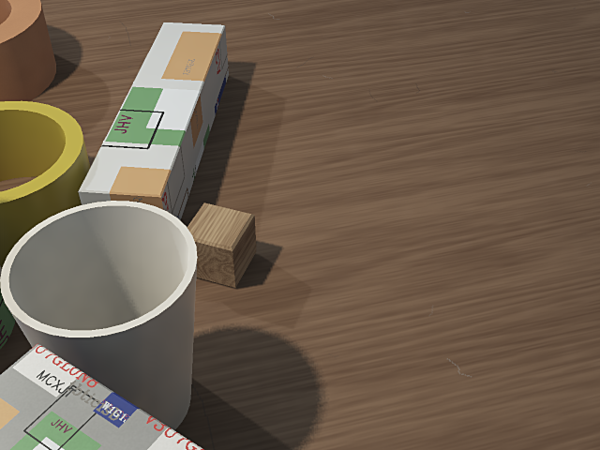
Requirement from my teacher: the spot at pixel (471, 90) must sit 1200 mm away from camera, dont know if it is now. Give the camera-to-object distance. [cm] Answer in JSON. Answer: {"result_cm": 52.7}
